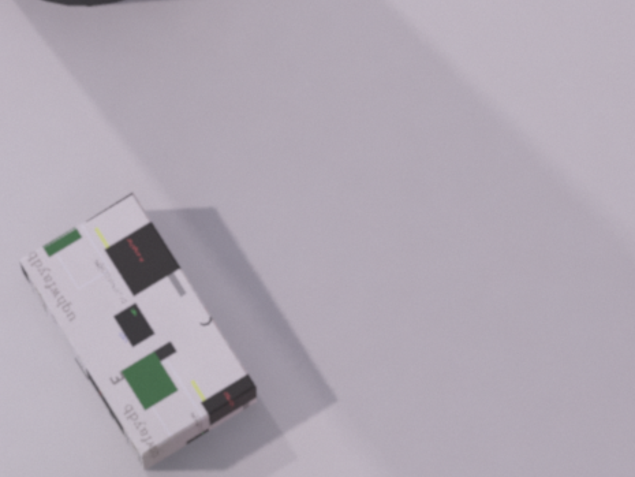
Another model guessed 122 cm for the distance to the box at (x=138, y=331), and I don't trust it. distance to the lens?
around 118 cm
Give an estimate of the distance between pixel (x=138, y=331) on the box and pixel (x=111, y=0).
around 12 cm
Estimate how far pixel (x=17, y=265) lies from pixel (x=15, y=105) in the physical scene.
around 5 cm
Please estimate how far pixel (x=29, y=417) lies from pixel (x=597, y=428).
around 18 cm
